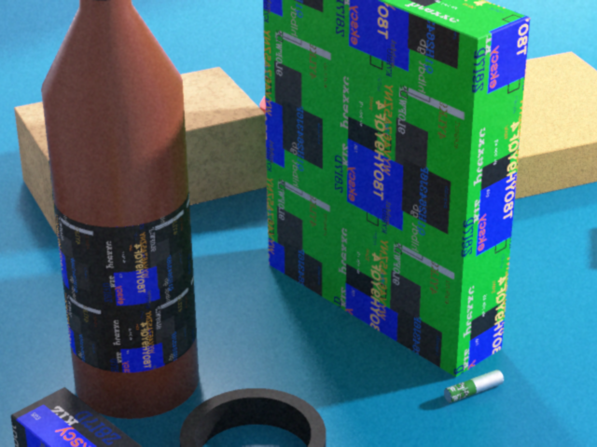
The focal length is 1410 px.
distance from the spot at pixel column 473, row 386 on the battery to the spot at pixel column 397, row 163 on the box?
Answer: 6.5 inches.
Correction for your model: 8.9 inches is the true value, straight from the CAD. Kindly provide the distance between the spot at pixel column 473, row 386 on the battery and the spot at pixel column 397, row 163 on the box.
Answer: 8.9 inches.
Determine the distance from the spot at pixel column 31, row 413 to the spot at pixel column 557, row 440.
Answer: 18.9 inches.
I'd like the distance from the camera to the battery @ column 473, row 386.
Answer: 52.9 inches.
